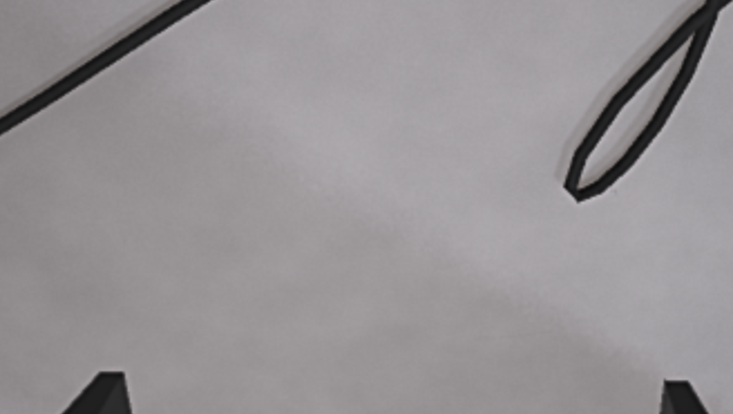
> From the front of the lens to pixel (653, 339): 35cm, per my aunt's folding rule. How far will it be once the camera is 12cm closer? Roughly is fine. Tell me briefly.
That comes to 23cm.
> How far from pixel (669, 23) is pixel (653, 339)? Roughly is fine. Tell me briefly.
13cm
